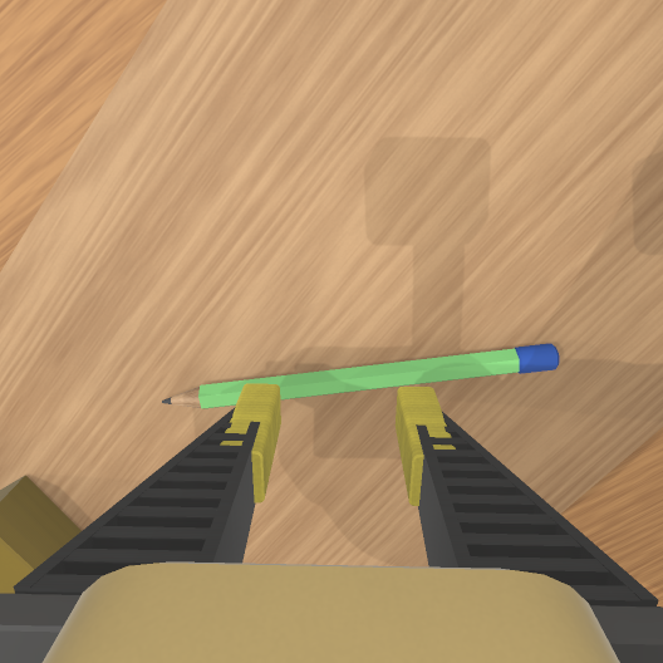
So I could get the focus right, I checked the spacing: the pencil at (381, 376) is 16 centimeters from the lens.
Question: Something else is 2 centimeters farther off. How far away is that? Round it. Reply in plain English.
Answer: It works out to 18 centimeters.

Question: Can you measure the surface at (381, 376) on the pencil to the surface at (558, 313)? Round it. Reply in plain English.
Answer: 6 centimeters

